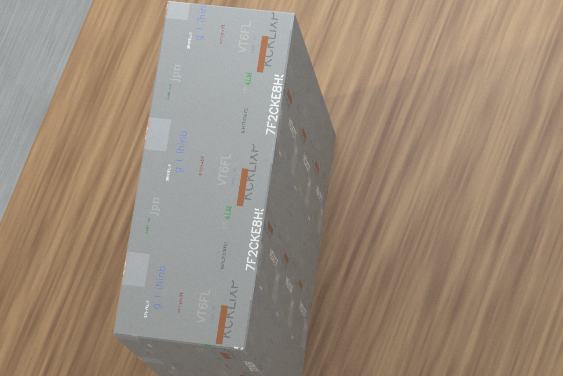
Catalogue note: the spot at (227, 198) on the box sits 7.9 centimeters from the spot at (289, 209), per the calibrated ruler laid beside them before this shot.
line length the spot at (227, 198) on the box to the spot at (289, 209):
7.9 centimeters
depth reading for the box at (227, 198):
94.1 centimeters
